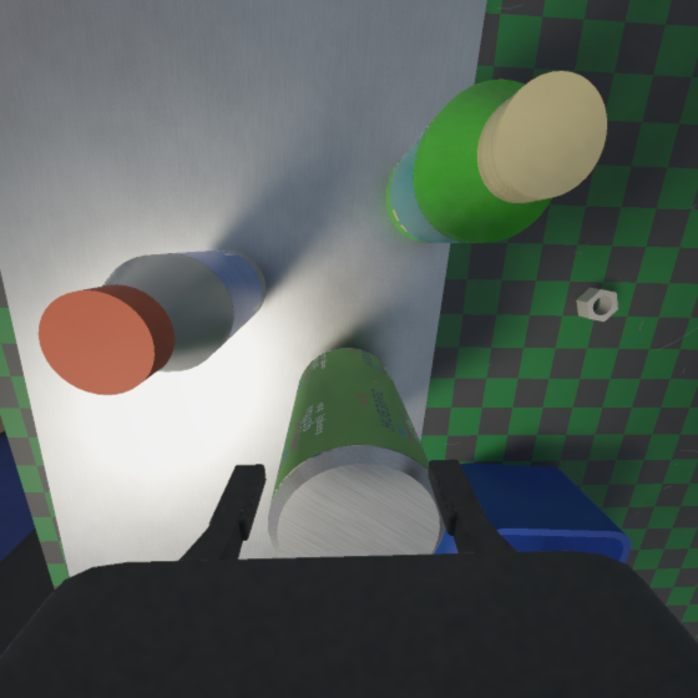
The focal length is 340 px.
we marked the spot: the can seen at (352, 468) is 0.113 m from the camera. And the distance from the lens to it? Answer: 0.113 m.
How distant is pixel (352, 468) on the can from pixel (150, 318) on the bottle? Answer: ~0.076 m.
